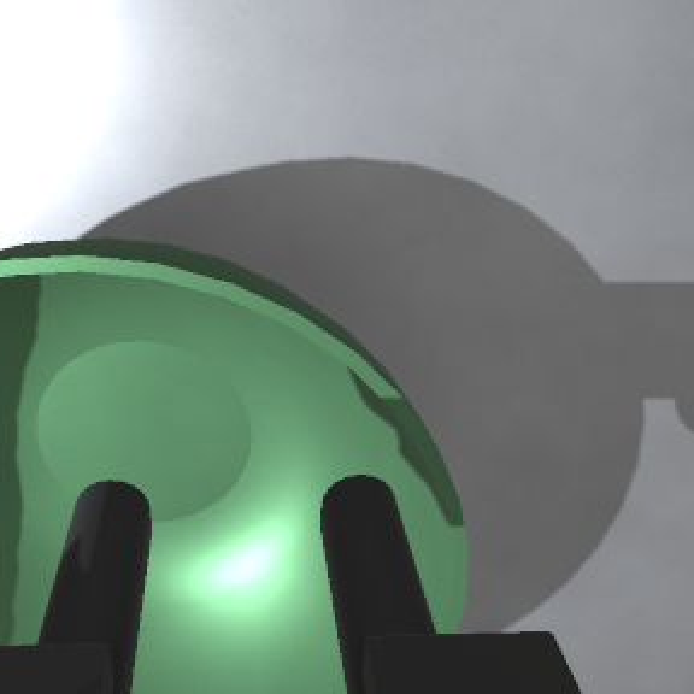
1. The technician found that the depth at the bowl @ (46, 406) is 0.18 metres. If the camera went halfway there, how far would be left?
That comes to 0.09 metres.
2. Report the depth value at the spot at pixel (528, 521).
0.216 metres.
